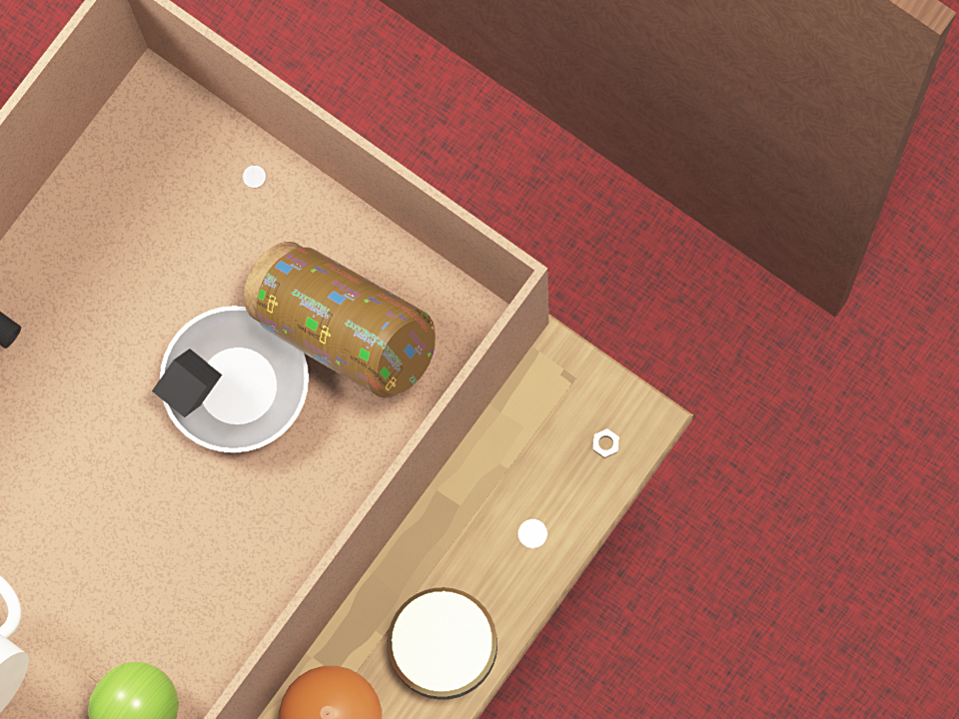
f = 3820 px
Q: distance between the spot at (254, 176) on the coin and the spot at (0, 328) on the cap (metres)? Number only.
0.23

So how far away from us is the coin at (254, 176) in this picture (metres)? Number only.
3.05

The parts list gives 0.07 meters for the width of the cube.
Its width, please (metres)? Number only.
0.07

